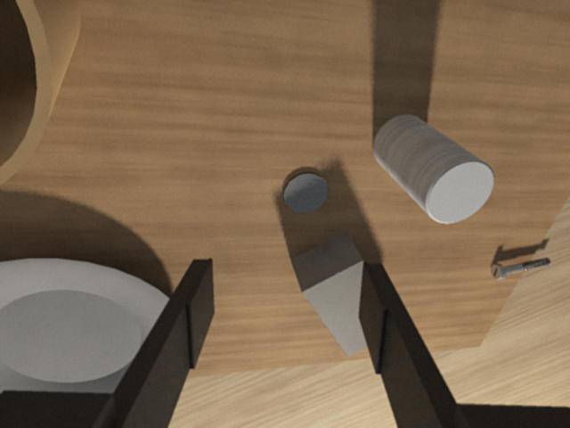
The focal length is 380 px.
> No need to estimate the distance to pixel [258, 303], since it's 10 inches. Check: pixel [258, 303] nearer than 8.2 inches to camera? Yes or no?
No
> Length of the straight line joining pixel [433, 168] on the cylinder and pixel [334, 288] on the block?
3.7 inches
